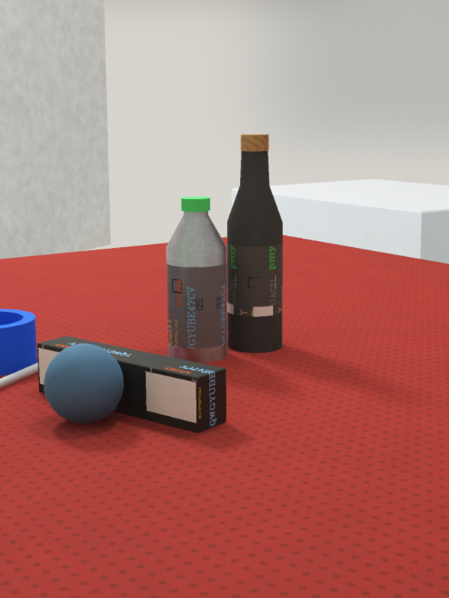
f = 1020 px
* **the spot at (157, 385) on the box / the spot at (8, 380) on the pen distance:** 19 cm
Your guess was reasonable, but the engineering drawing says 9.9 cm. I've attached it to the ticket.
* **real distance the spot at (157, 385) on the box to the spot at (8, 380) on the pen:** 9.9 cm
